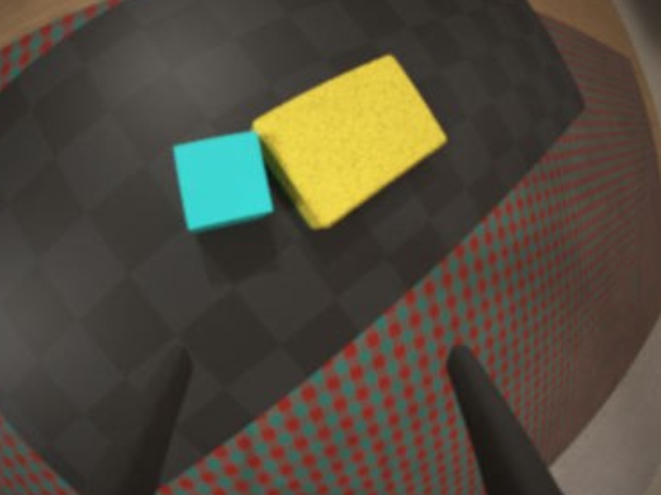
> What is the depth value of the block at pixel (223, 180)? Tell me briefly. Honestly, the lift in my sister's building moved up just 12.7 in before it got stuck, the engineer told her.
Depth: 5.6 in.
